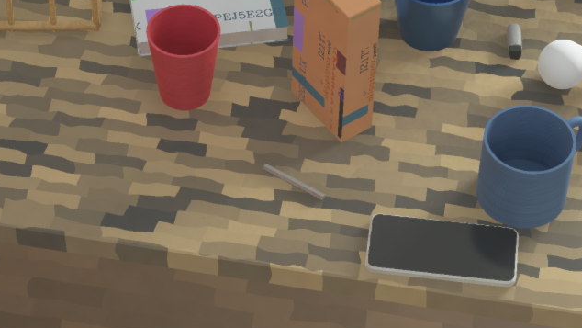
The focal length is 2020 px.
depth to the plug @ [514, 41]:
2.15 m
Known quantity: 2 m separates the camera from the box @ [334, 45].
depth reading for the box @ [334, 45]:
2 m
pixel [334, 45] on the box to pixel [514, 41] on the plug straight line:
0.26 m
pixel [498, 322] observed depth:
2.93 m
